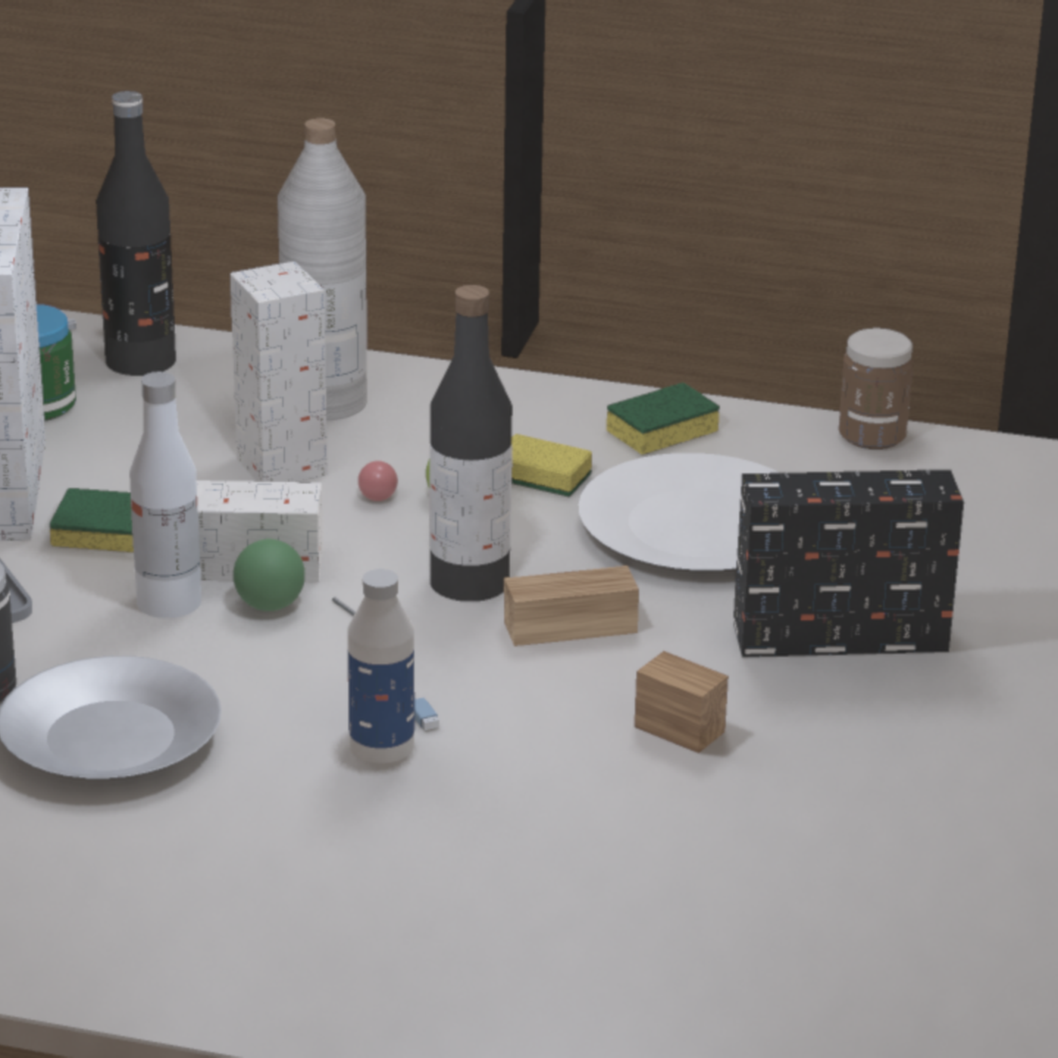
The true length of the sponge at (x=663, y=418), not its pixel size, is 0.4 ft.
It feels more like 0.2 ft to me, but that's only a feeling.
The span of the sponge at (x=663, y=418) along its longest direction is 0.4 ft.
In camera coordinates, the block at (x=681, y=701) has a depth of 8.5 ft.
